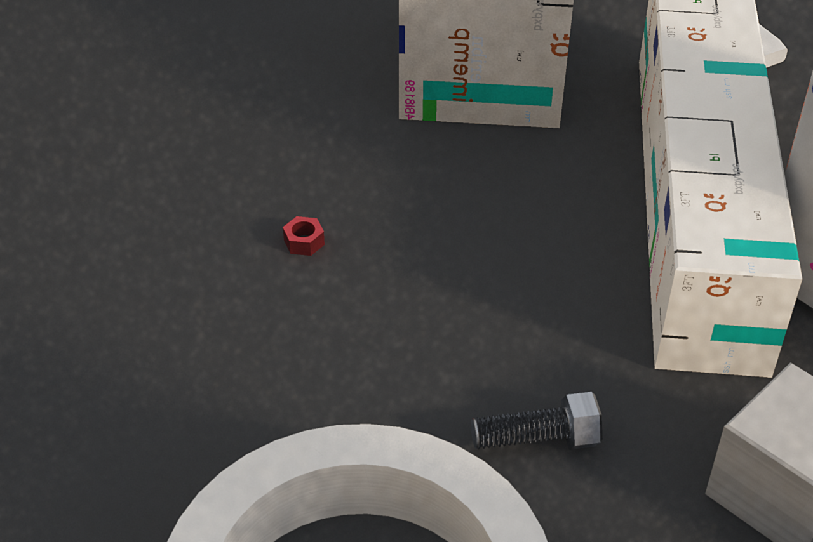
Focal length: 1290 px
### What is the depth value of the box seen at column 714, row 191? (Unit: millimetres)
414 mm.

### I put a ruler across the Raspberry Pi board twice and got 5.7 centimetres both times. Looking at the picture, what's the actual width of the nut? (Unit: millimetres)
14 mm.

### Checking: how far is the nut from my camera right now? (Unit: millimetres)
465 mm.

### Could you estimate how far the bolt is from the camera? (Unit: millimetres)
391 mm.

